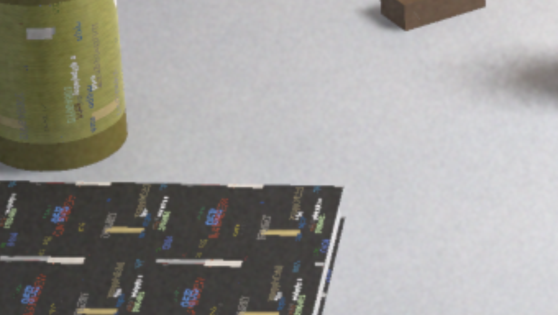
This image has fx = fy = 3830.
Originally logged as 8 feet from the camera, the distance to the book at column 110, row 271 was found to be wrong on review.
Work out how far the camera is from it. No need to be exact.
5 feet.
